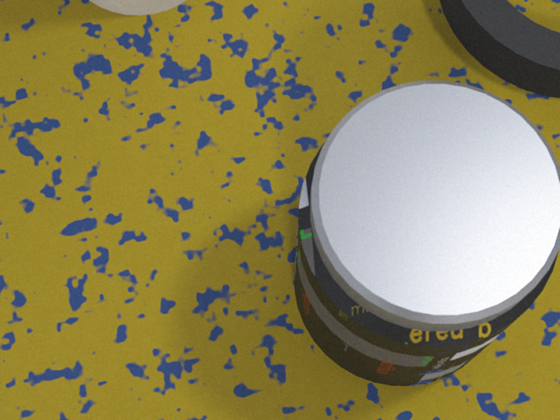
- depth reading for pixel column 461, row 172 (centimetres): 29.4
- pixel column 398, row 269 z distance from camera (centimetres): 28.6
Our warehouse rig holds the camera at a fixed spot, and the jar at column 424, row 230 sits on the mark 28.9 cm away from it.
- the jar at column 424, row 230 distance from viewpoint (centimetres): 28.9
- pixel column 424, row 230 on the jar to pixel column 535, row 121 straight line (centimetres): 14.3
